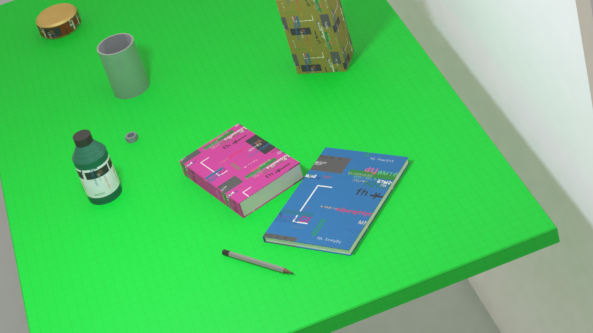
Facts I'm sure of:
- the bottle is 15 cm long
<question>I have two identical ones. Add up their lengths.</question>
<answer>That would be 30 cm.</answer>
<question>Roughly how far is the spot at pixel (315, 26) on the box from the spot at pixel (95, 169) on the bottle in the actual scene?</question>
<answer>Measured in 3D, the distance from the spot at pixel (315, 26) on the box to the spot at pixel (95, 169) on the bottle is 52 cm.</answer>
